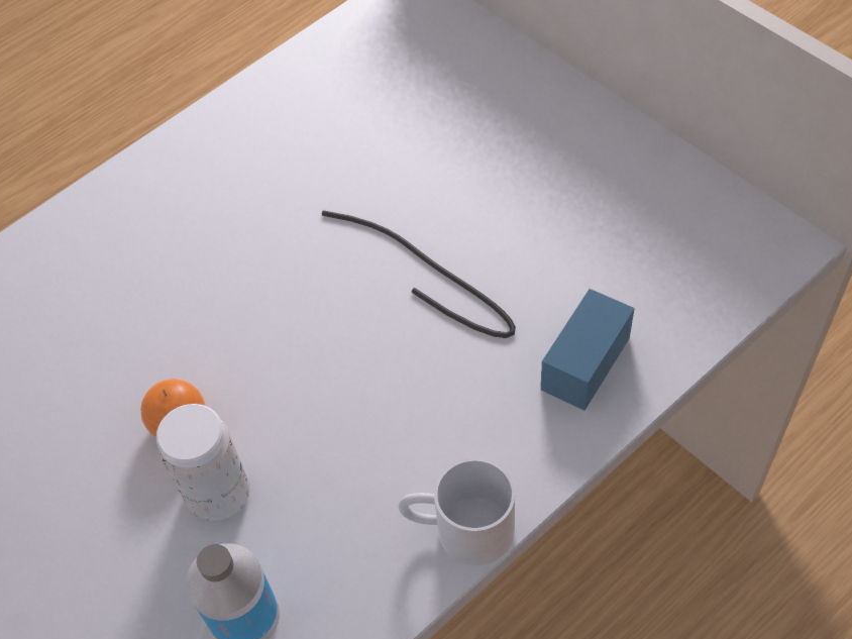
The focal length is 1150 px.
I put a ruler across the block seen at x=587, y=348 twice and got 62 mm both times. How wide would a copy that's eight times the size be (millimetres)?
496 mm

